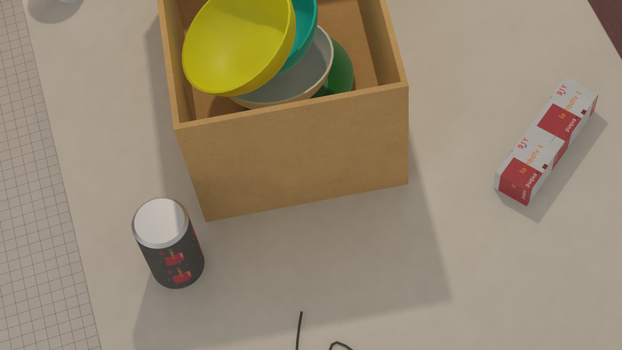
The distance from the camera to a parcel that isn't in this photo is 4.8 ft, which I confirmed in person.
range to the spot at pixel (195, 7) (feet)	5.1
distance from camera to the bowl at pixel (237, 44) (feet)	4.4
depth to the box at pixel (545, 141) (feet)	4.4
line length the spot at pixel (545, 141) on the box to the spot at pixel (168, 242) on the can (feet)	1.6
